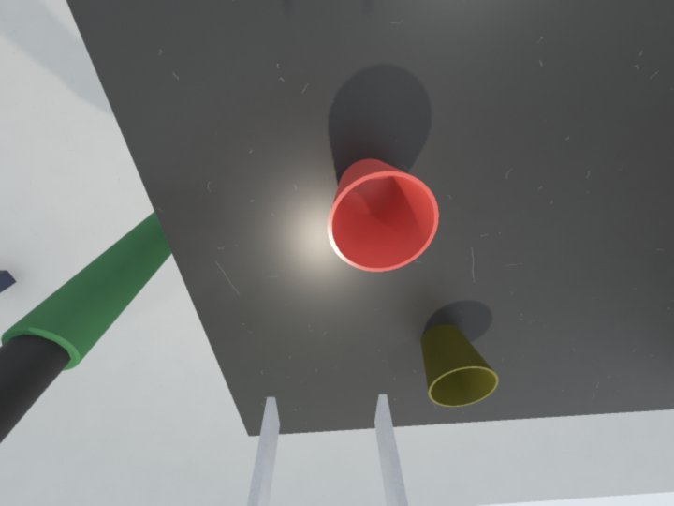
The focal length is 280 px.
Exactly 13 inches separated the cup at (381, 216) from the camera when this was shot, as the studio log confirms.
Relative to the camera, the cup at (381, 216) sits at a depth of 13 inches.
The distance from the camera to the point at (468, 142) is 12 inches.
